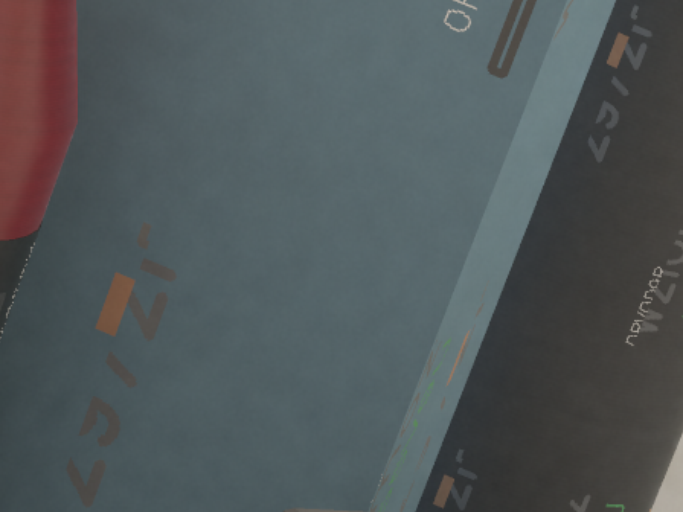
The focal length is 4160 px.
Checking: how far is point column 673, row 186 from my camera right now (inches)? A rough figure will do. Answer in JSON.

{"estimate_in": 24}

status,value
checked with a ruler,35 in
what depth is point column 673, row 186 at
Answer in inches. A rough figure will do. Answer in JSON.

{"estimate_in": 35}

